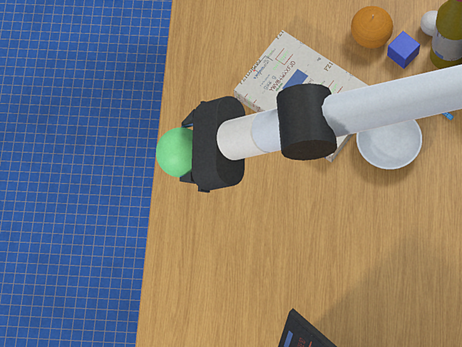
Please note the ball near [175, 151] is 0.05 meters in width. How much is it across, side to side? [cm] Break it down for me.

Actual size = 5.0 cm (as stated)
So the width is 5.0 cm.
